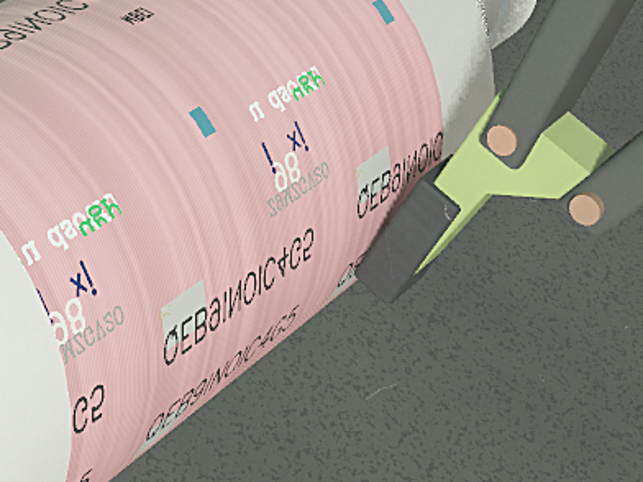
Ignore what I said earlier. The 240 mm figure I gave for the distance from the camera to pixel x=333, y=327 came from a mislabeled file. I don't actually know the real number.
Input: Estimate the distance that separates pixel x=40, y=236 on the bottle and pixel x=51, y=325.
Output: About 11 mm apart.
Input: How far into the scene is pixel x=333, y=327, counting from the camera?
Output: I'd estimate 490 mm.
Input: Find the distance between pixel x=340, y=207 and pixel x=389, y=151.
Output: About 16 mm.
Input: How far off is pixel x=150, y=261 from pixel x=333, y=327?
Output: The distance is about 243 mm.
